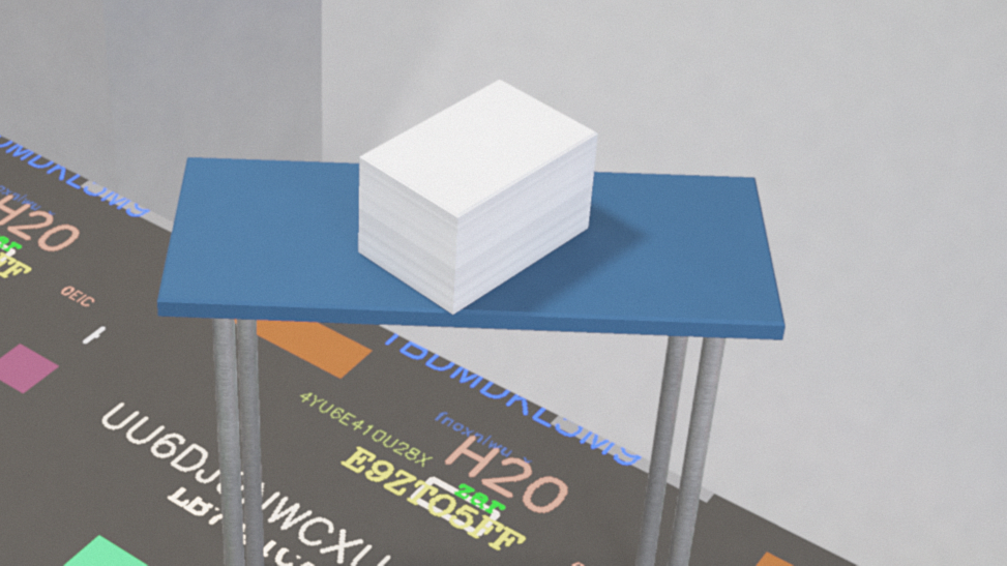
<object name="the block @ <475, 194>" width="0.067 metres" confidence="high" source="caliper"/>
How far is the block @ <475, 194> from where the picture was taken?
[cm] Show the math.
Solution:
Real size ~ 6.7 cm (your figure)
Endpoints: (430, 118), (525, 266)
Size in the image = sqrt((525 - 430)**2 + (266 - 118)**2) = 176 px
Focal length ~ 1870 px
Distance = focal length * real size / size in the image = 1870 * 6.7 / 176 = 71.2 cm
